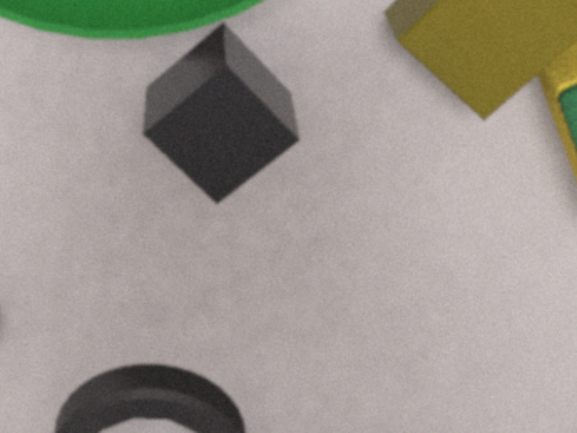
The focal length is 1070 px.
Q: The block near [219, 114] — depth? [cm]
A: Roughly 37.2 centimetres.
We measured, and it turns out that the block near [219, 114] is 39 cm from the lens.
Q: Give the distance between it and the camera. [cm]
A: 39 centimetres.
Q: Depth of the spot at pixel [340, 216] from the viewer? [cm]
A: Roughly 46.6 centimetres.
